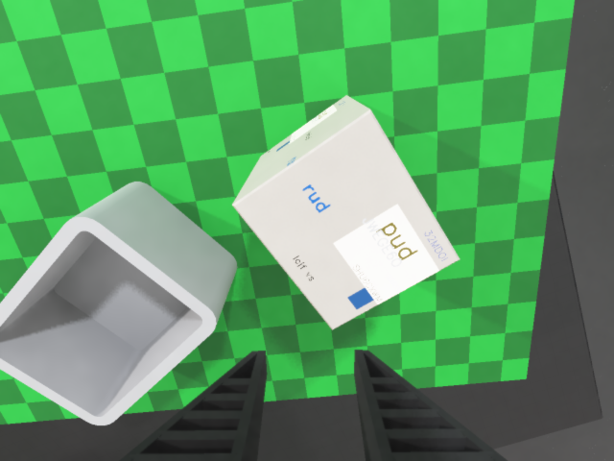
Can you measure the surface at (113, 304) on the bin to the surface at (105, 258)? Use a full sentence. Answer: Measured in 3D, the distance from the surface at (113, 304) on the bin to the surface at (105, 258) is 3.8 centimeters.
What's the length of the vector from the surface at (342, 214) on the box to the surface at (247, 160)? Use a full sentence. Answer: The direct distance between the surface at (342, 214) on the box and the surface at (247, 160) works out to 11 centimeters.
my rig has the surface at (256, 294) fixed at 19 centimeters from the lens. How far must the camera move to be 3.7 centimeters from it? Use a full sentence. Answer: That comes to 15.3 centimeters.
